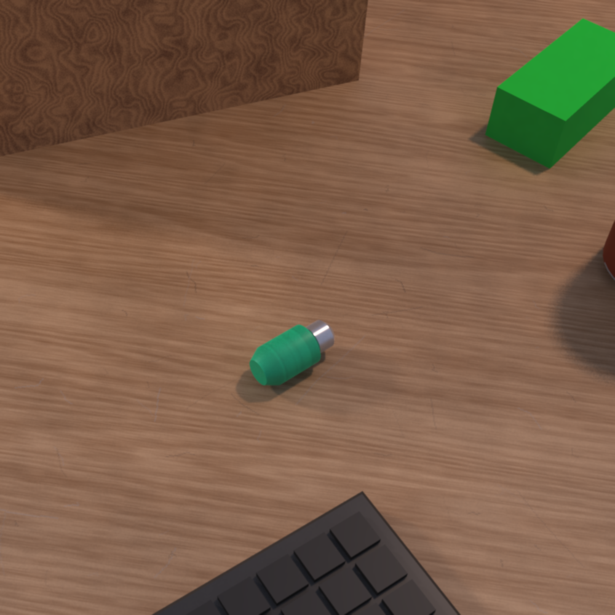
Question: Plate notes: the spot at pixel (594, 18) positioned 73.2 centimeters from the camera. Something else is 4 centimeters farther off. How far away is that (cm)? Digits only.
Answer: 77.2

